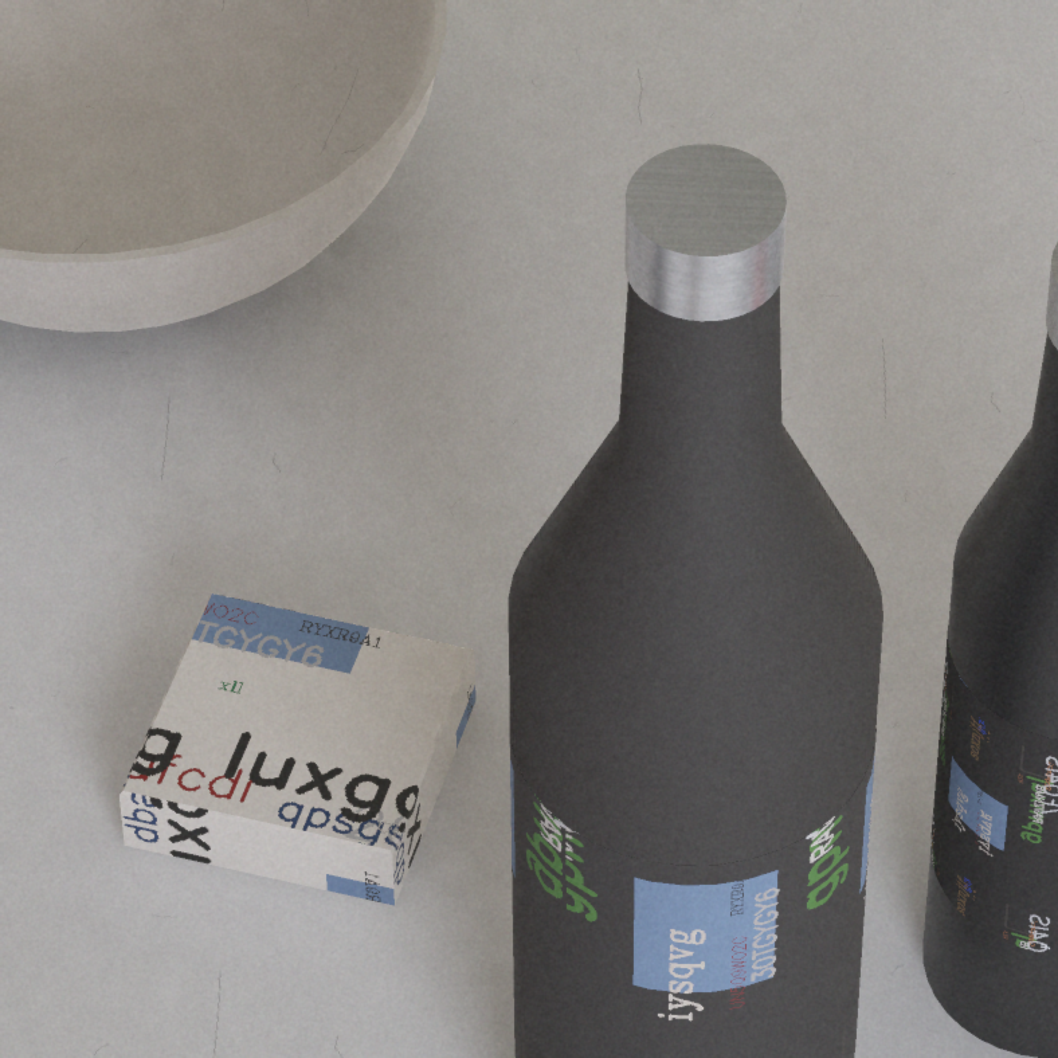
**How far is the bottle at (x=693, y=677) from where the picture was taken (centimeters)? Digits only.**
101.6

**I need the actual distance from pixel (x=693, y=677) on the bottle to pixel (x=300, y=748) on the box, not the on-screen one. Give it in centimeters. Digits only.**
24

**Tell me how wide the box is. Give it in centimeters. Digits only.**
7

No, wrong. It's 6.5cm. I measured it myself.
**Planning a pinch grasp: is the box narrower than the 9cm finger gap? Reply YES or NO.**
YES

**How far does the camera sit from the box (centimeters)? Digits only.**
113.8

